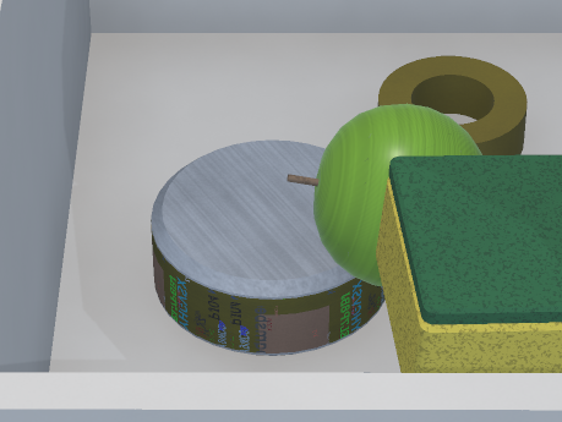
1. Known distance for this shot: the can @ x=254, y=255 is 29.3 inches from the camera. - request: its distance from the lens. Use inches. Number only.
29.3
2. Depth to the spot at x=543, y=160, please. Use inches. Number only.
24.4
